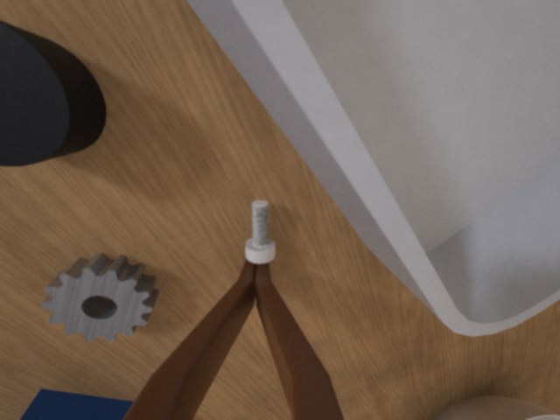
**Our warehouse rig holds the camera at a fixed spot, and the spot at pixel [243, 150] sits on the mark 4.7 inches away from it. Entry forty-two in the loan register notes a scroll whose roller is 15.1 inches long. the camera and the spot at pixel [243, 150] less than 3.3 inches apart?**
no

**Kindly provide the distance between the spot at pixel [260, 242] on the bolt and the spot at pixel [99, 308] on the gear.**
~3.9 inches

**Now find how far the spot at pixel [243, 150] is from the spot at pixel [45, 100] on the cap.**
~2.9 inches

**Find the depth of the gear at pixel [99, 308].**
~5.1 inches

